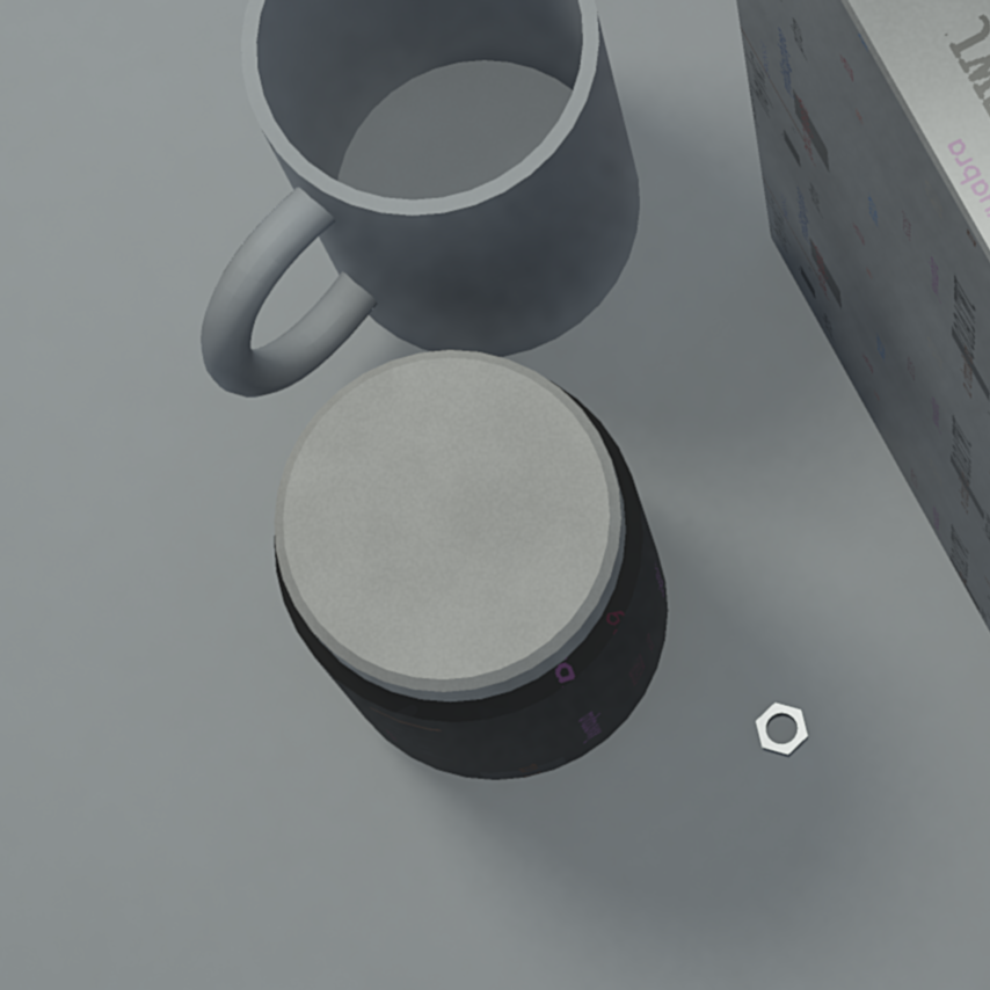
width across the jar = 70 millimeters
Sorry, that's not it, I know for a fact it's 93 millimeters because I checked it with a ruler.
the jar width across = 93 millimeters
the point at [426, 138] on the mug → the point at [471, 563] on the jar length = 200 millimeters
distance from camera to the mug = 1195 millimeters
